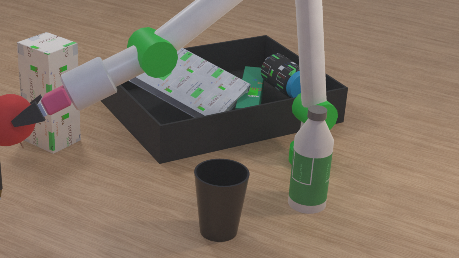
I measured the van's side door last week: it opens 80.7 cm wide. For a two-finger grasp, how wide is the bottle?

6.1 cm

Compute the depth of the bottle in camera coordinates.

128.6 cm

